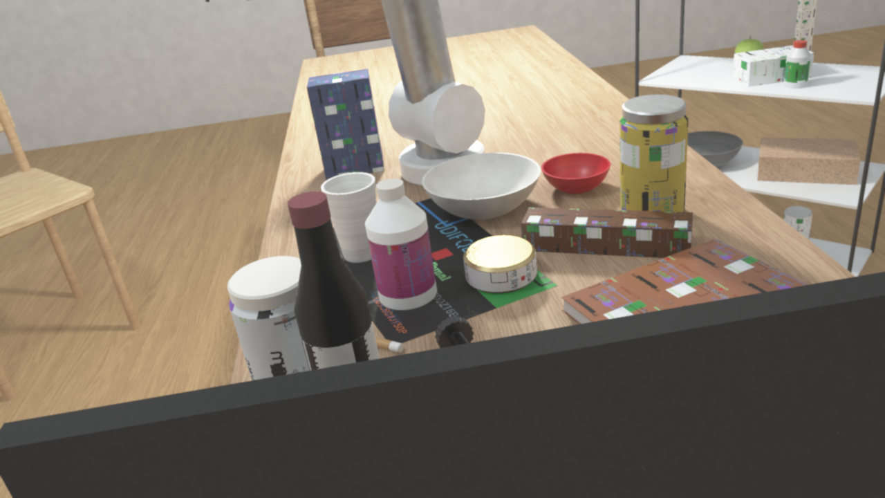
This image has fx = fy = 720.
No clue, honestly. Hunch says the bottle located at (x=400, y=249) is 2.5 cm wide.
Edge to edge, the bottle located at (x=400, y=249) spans 6.6 cm.
